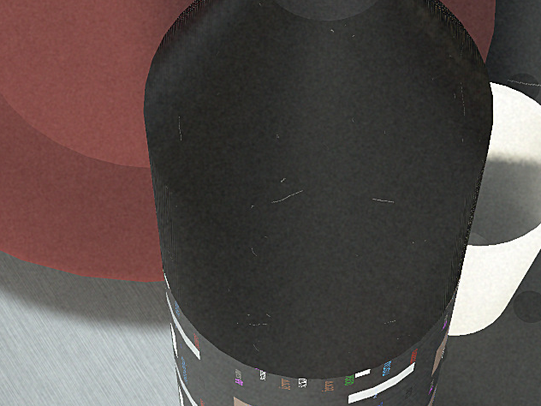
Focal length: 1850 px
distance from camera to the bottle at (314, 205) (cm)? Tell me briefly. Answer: The camera depth at the bottle at (314, 205) is 44 centimetres.
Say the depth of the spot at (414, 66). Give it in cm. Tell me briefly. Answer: The depth of the spot at (414, 66) is 43 centimetres.
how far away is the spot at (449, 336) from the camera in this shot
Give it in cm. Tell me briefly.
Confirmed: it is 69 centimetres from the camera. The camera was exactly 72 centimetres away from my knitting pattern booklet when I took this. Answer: The spot at (449, 336) sits 69 centimetres from the camera.
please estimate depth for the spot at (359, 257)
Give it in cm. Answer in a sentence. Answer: The camera sees the spot at (359, 257) at a depth of 45 centimetres.
